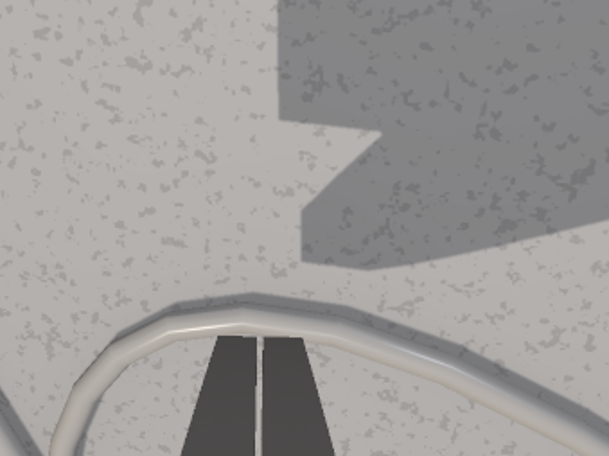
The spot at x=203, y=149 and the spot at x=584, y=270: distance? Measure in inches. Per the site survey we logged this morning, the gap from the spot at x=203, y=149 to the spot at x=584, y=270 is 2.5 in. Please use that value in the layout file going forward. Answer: 2.5 in
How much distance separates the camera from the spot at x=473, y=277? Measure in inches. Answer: 5.4 in
